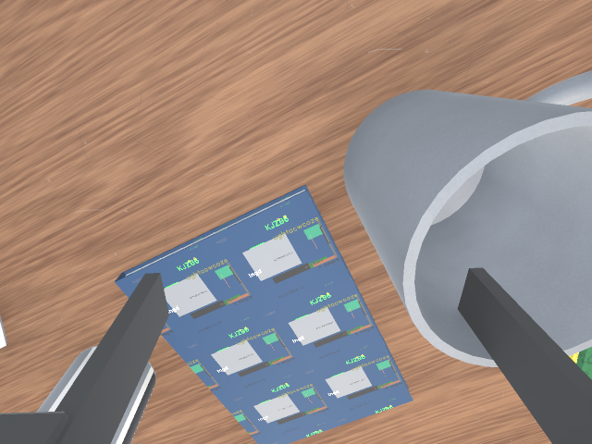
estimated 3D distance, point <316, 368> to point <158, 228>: 13 cm
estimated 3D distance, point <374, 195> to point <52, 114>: 15 cm
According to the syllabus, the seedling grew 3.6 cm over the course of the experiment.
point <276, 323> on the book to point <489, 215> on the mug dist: 13 cm
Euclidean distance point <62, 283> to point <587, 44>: 30 cm
